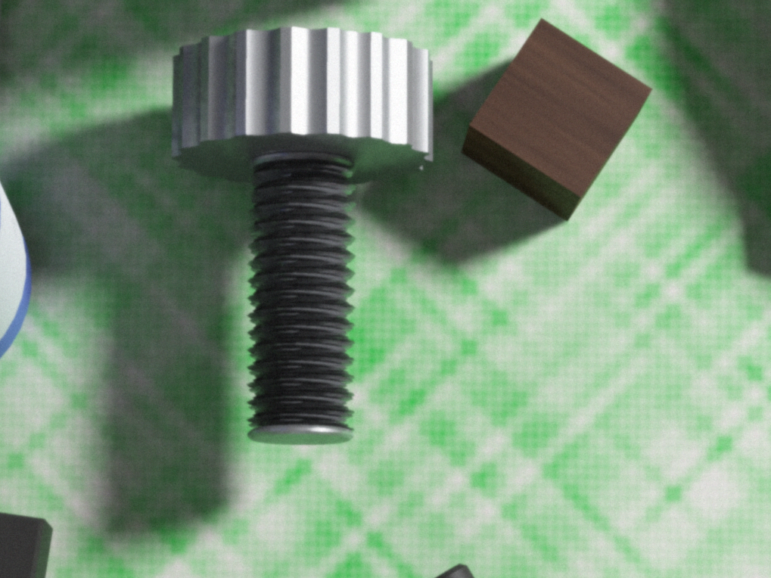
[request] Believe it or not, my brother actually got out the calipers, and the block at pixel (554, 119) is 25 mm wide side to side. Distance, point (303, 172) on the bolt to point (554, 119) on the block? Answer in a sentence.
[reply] Between point (303, 172) on the bolt and point (554, 119) on the block, the distance is 49 mm.
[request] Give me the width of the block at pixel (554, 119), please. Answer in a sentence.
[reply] The span of the block at pixel (554, 119) from edge to edge is 25 mm.
